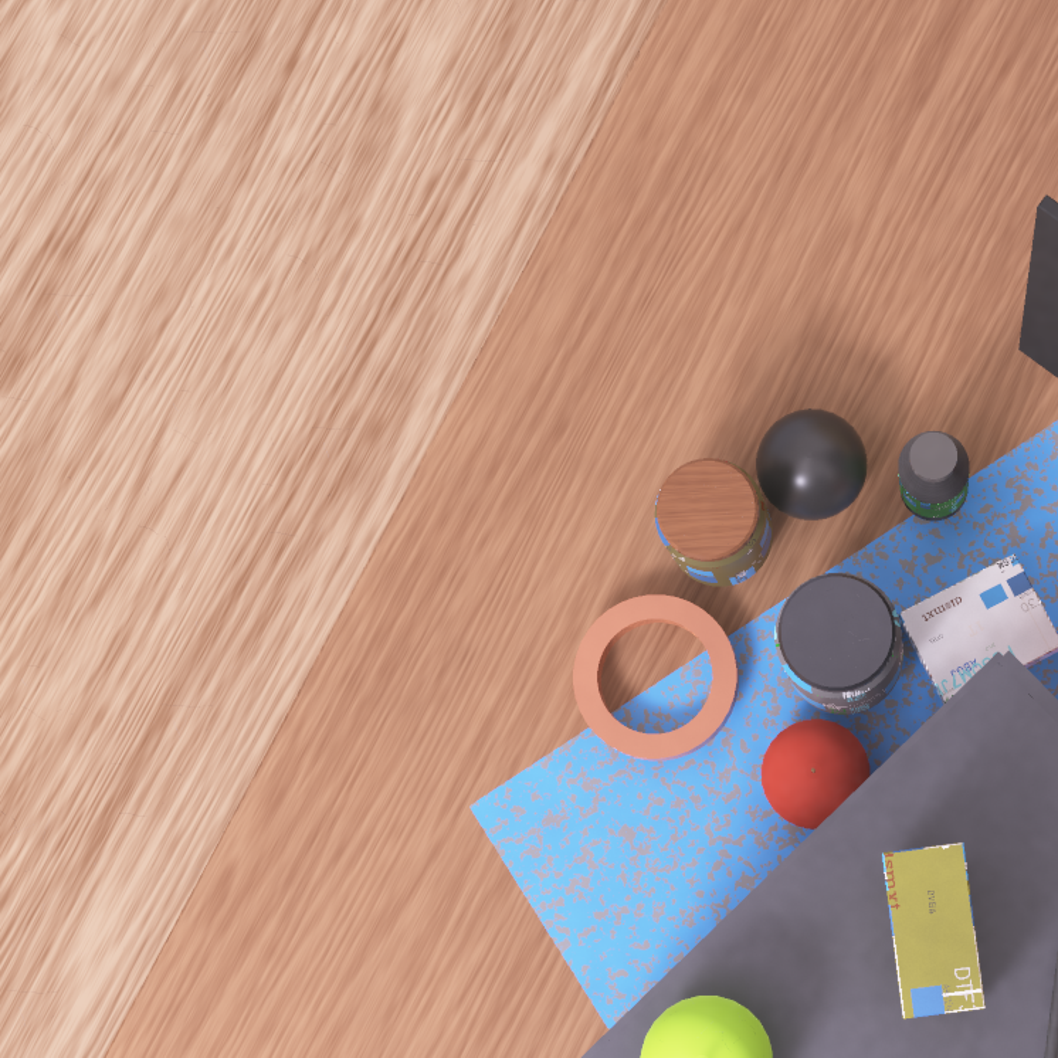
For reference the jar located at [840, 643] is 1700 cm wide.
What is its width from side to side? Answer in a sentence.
1700 cm can't be right. It looks like about 8 cm.
